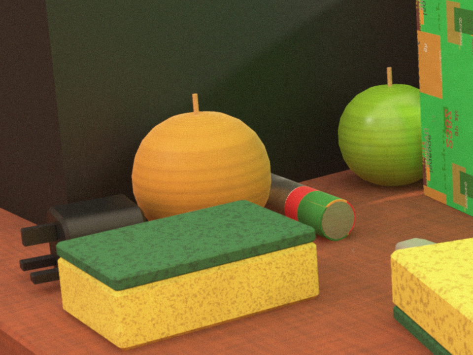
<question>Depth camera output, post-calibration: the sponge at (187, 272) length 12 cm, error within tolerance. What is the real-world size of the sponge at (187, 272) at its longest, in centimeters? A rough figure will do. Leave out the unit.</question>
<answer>12</answer>
